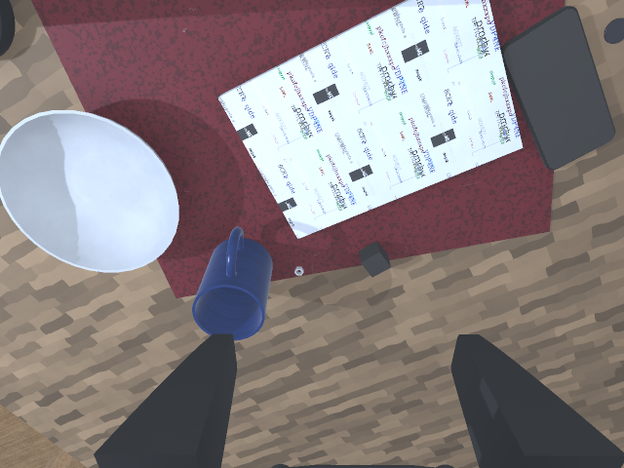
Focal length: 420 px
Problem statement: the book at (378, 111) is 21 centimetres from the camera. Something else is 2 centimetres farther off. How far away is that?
It works out to 23 centimetres.

